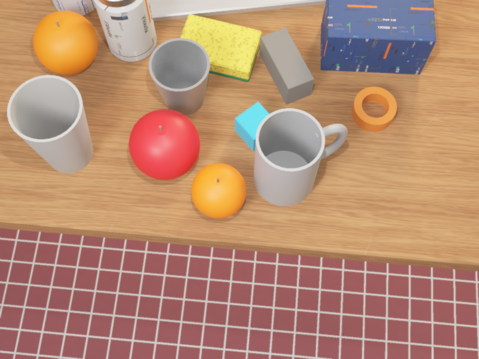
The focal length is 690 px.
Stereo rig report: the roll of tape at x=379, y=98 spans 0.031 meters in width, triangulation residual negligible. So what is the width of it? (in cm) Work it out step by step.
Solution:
Physical span = 3.1 cm, as given
Answer: 3.1 cm
